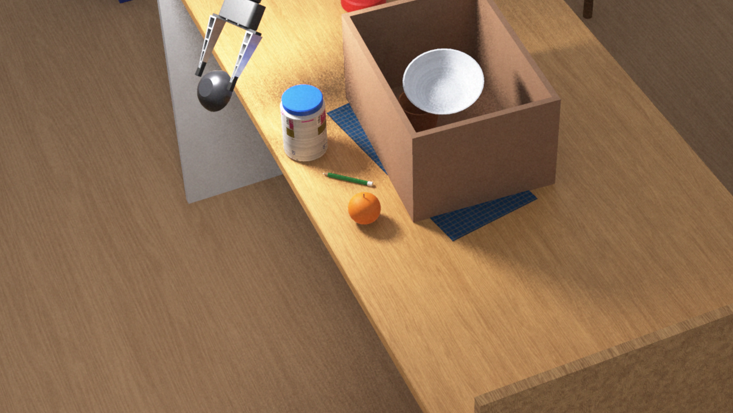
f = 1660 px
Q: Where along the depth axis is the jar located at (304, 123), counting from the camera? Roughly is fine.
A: 3.3 m
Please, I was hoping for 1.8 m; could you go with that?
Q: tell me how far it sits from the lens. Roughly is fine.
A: 3.3 m
